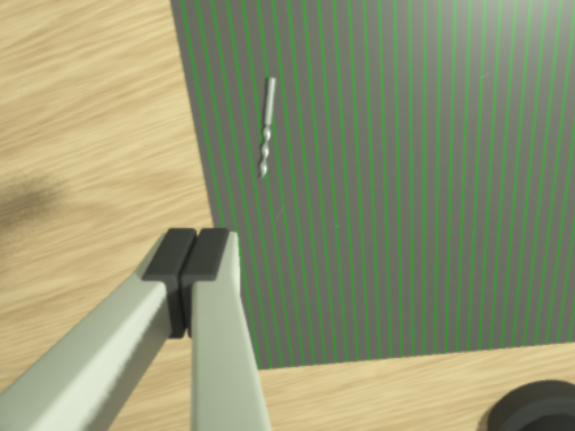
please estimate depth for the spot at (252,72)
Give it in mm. 286 mm
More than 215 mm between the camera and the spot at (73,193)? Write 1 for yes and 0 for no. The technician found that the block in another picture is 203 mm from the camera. 1
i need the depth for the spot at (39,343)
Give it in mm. 375 mm
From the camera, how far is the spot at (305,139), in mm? 304 mm
